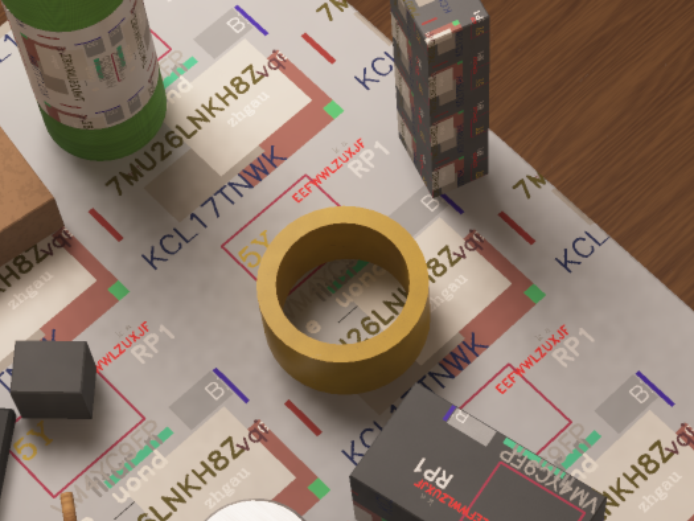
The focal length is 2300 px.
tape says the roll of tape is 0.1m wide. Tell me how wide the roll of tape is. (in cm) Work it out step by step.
Actual span = 10.0 cm, as given
No estimate is needed, so the answer is 10.0 cm.
